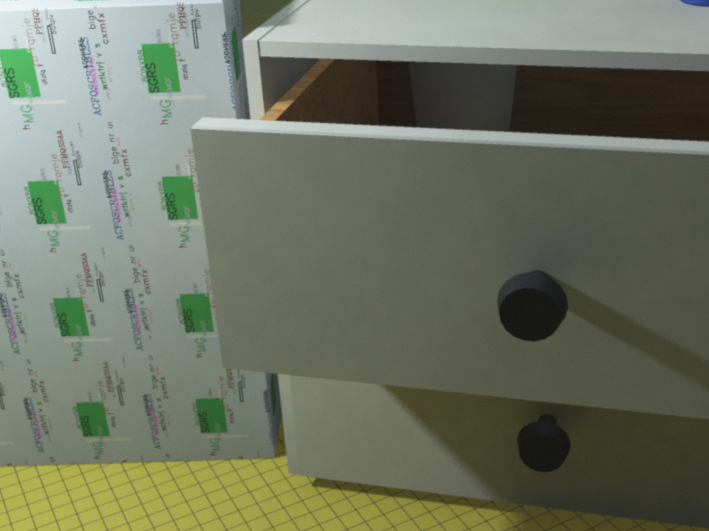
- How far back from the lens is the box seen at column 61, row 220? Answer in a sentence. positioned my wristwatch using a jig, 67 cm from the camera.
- I'd say 56.8 cm.
